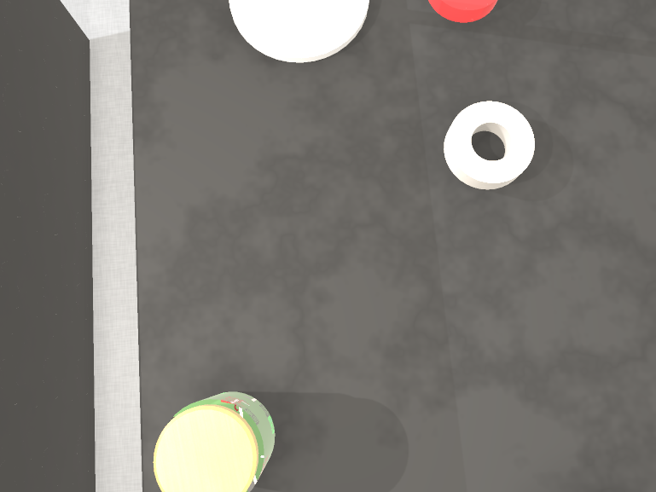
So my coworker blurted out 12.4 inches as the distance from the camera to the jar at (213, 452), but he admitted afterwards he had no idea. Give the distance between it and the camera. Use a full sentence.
The camera is separated from the jar at (213, 452) by 14.2 inches.

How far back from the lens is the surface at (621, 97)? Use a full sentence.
Along the camera's viewing axis, the surface at (621, 97) is 20.5 inches out.

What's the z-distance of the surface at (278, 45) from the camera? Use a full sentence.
The depth of the surface at (278, 45) is 20 inches.

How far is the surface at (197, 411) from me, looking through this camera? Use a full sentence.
In camera coordinates, the surface at (197, 411) has a depth of 14.4 inches.

